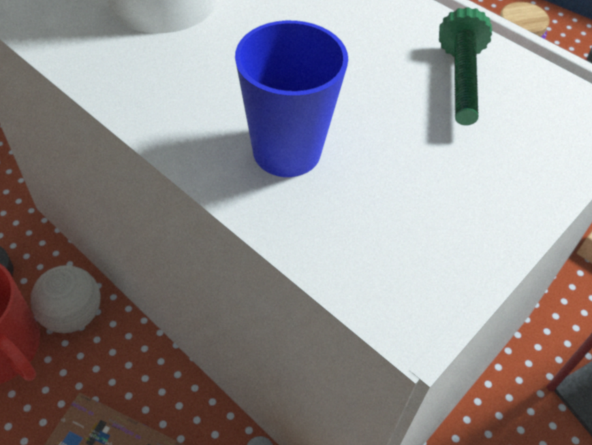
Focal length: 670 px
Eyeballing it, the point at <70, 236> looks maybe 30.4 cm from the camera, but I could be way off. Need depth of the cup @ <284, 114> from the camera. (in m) The range from the camera to the cup @ <284, 114> is 0.379 metres.
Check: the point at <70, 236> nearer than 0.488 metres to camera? No.
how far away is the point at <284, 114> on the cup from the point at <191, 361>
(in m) A straight line from the point at <284, 114> on the cup to the point at <191, 361> would be 0.367 metres long.
